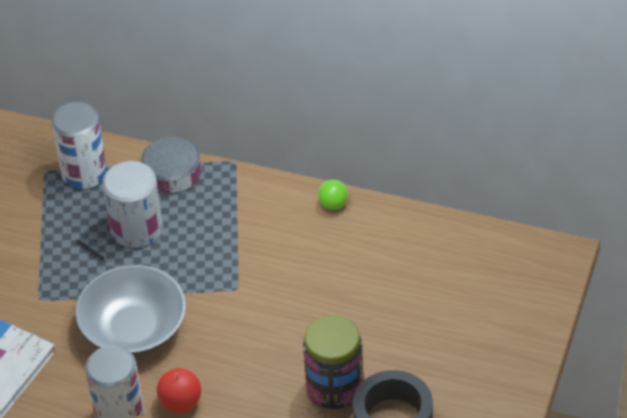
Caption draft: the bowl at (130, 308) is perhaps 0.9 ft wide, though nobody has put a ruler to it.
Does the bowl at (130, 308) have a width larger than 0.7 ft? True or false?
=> false
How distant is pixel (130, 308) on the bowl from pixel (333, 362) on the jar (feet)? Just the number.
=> 1.1
